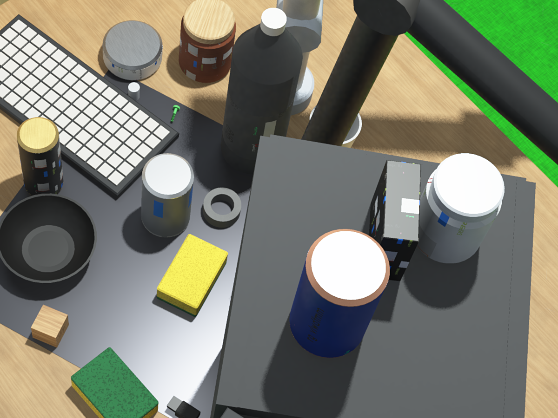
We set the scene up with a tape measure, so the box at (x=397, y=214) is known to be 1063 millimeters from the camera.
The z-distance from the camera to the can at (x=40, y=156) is 1627 millimeters.
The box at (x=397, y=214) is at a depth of 1063 millimeters.
